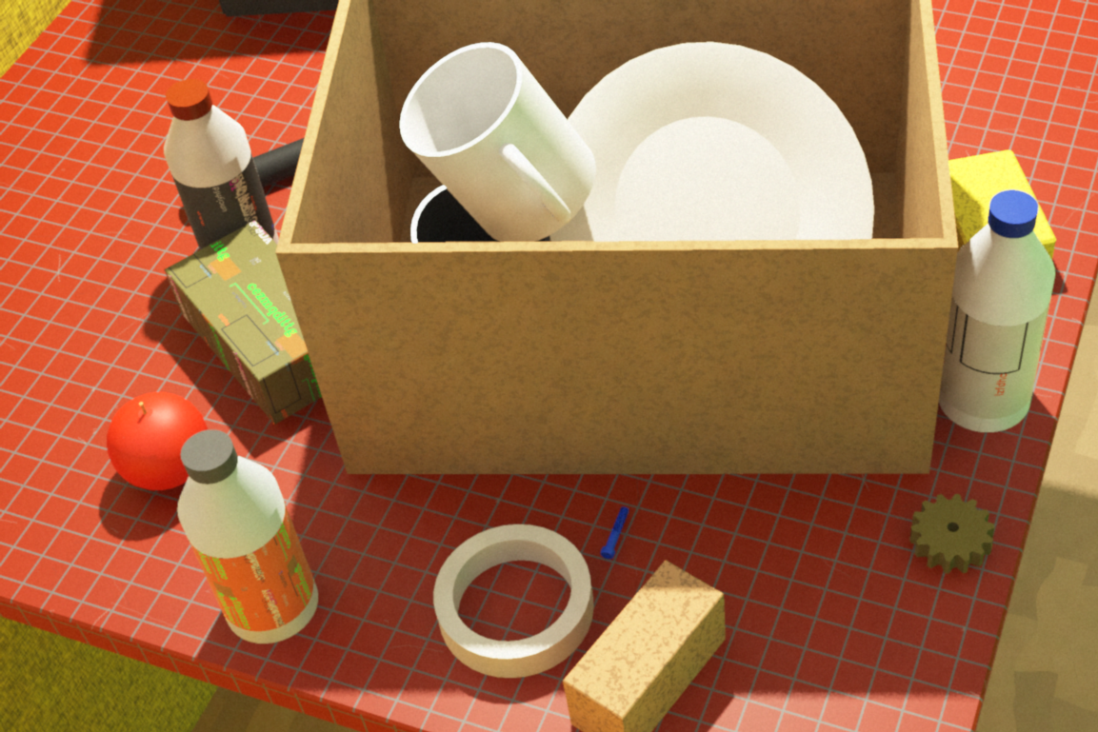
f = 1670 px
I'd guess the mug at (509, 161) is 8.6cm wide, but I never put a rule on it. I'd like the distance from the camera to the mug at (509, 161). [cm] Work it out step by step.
Physical size ≈ 8.5 cm
Opposite edges: (446, 187), (553, 103)
Size in the image = √((553 − 446)² + (187 − 103)²) = 136 px
Distance from the camera = focal length × physical size / size in the image = 1670 × 8.5 / 136 = 104.4 cm
